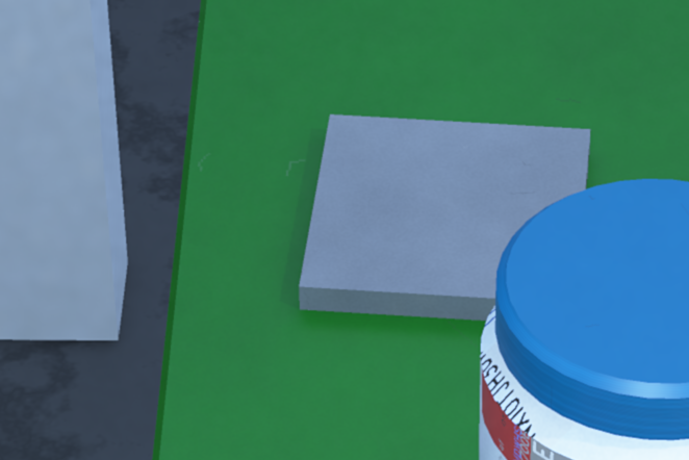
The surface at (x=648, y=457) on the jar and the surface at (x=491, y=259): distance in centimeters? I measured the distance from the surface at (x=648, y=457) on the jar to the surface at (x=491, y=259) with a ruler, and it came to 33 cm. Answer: 33
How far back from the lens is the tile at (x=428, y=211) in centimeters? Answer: 122.4
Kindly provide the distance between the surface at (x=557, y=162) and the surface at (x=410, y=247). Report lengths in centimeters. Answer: 7.2
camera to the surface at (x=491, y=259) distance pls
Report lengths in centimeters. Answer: 120.4
